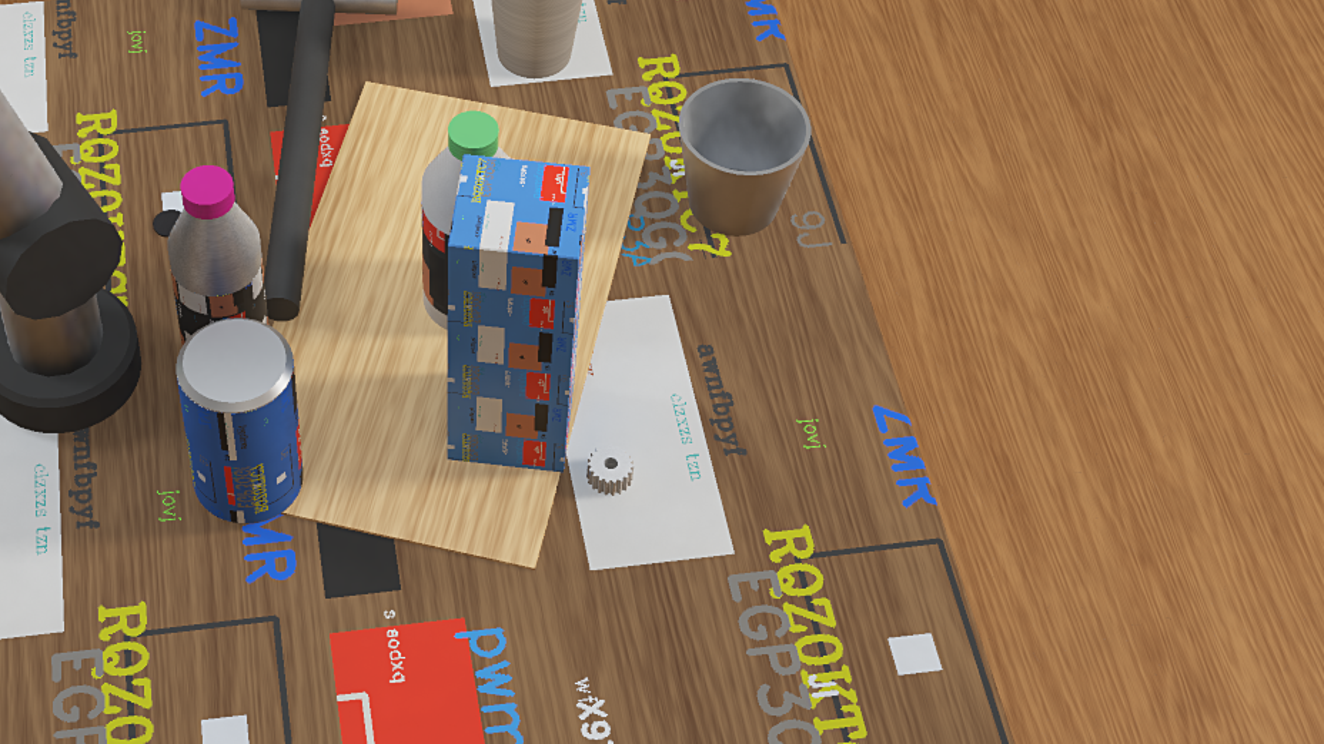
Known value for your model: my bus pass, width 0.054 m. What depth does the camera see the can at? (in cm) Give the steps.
Physical size ~ 6.4 cm
Endpoints: (184, 427), (297, 414)
Size in the image = sqrt((297 - 184)**2 + (427 - 414)**2) = 114 px
Focal length ~ 2270 px
Distance = focal length * physical size / size in the image = 2270 * 6.4 / 114 = 127.4 cm
